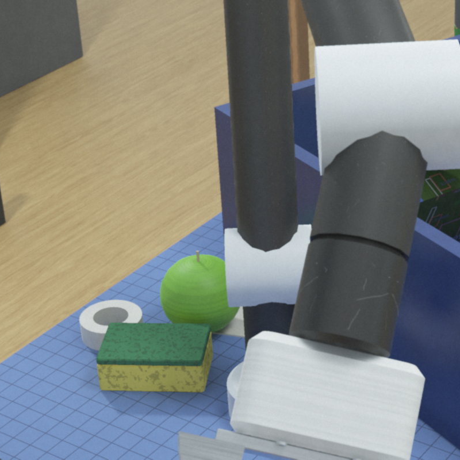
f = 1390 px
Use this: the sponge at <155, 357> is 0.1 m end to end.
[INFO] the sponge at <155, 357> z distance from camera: 1.2 m.
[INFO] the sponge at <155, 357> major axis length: 0.1 m.
